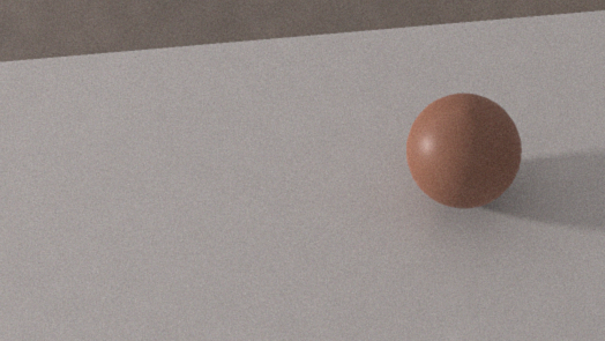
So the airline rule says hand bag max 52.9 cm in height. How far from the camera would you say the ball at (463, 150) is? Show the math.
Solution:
Physical size ≈ 4.2 cm
Opposite edges: (406, 150), (521, 150)
Size in the image = 521 - 406 = 115 px
Focal length ≈ 1900 px
Depth = focal length · physical size / size in the image = 1900 · 4.2 / 115 = 69.4 cm
